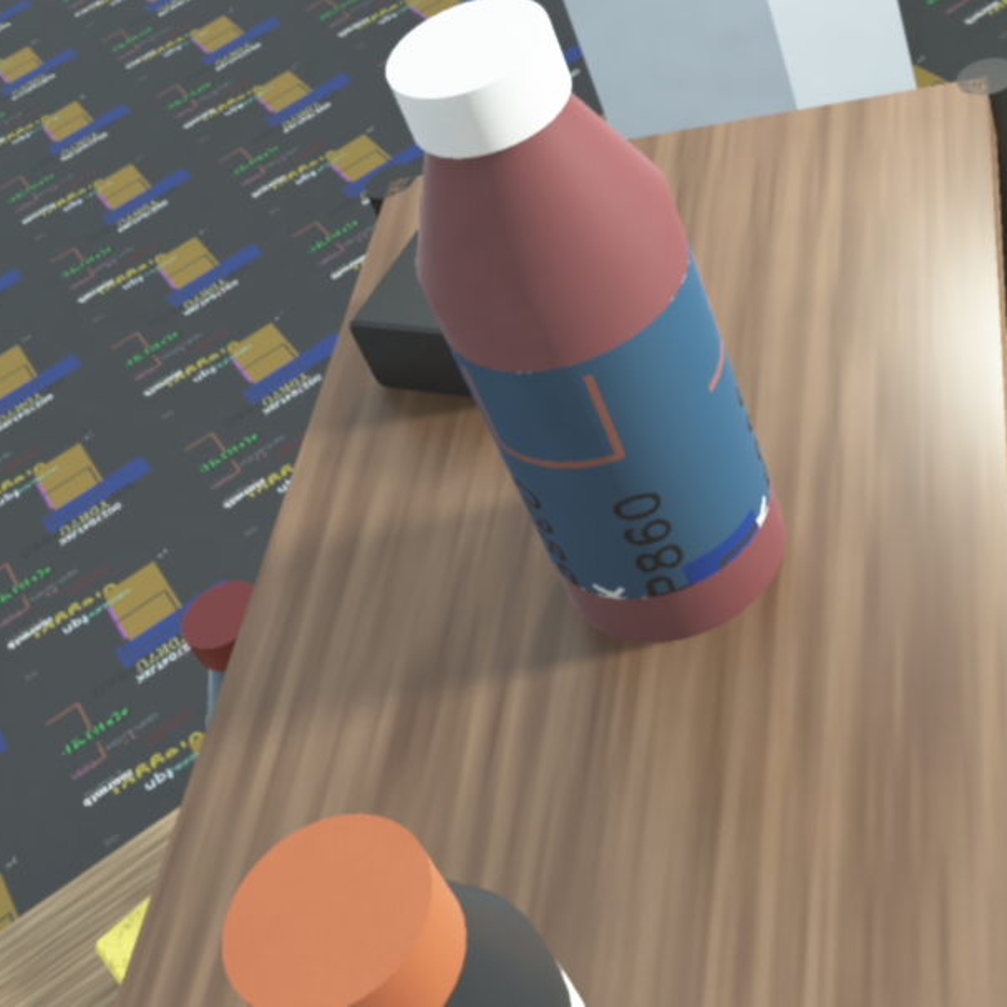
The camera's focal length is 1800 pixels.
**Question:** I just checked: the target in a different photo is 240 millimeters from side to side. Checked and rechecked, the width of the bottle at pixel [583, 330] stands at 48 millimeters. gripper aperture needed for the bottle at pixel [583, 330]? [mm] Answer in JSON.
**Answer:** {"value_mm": 48}

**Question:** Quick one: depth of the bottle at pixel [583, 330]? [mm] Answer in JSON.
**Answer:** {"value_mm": 324}

